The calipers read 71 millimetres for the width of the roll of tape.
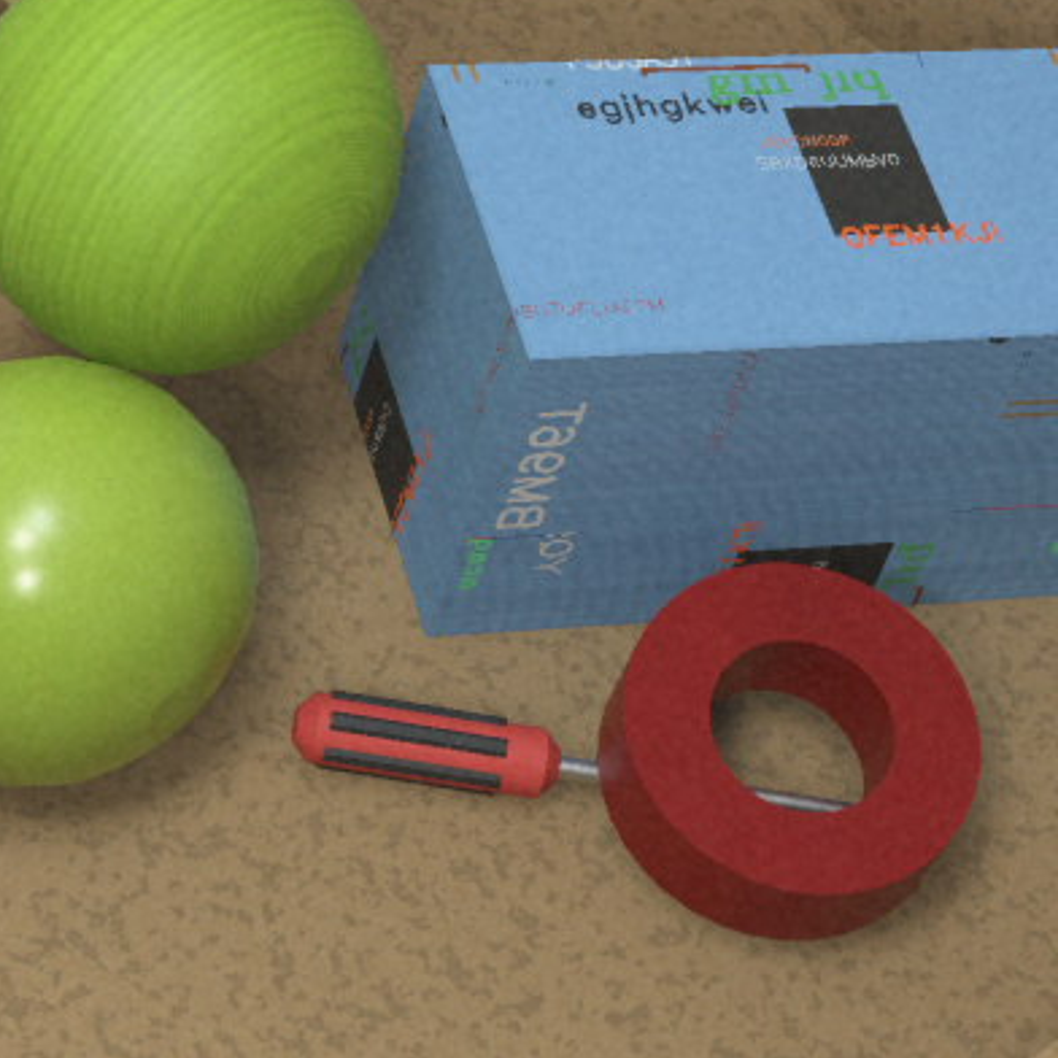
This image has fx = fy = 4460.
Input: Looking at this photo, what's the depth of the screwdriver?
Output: 880 millimetres
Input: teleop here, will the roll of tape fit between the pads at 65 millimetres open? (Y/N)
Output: N
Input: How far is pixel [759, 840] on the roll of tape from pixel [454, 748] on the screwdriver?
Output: 63 millimetres
